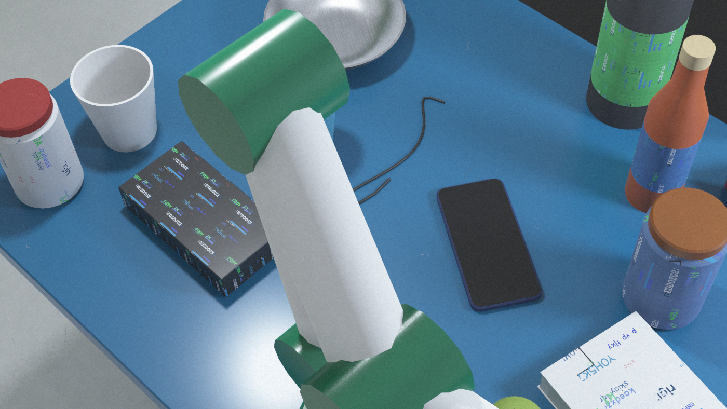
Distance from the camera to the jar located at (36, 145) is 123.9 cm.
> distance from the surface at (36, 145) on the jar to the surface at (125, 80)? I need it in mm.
Approximately 187 mm.
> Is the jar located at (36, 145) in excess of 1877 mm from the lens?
No.
